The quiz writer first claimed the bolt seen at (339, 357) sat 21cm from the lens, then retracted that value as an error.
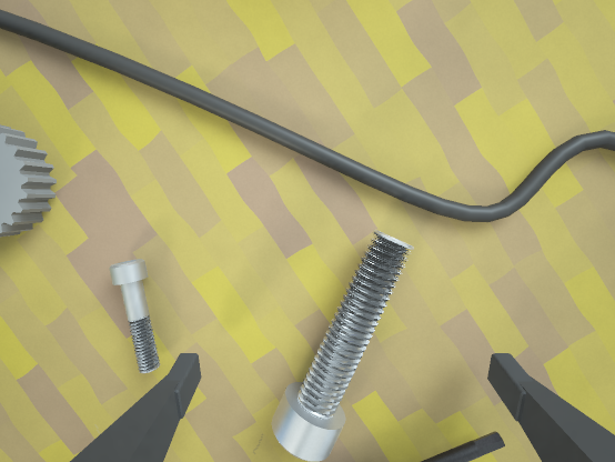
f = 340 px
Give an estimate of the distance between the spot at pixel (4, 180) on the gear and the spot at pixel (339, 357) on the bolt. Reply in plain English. Straight-line distance, the spot at pixel (4, 180) on the gear to the spot at pixel (339, 357) on the bolt: 13.4cm.
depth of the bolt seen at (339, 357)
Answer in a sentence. The z-distance from the camera to the bolt seen at (339, 357) is 11.9cm.
